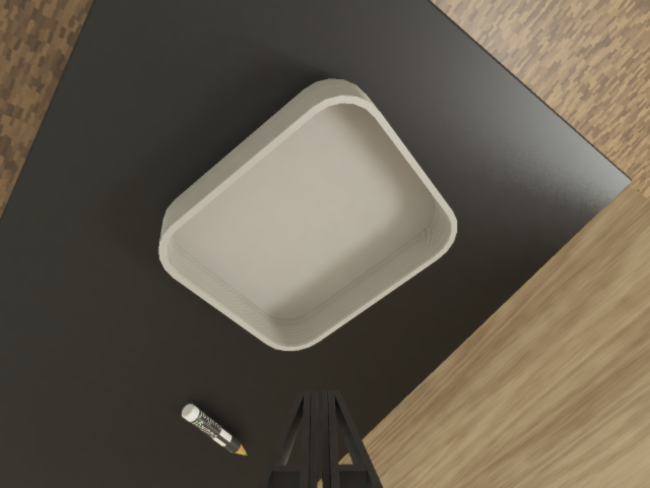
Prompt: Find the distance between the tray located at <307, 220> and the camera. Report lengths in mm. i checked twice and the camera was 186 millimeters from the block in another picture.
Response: About 470 millimeters.

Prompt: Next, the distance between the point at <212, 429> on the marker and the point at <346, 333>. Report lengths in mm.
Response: Around 209 millimeters.

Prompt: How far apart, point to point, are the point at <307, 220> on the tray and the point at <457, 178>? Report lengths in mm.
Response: approx 154 millimeters

